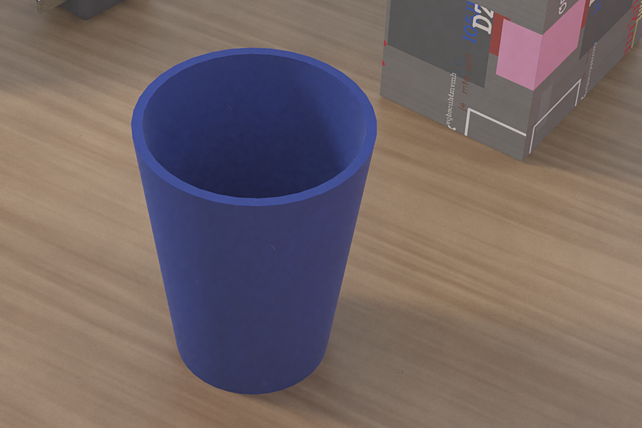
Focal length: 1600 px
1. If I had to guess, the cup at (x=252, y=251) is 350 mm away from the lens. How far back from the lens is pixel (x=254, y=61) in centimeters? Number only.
46.9
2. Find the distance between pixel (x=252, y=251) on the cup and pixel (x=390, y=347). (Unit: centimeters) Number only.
8.6
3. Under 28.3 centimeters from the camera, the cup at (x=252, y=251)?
No.
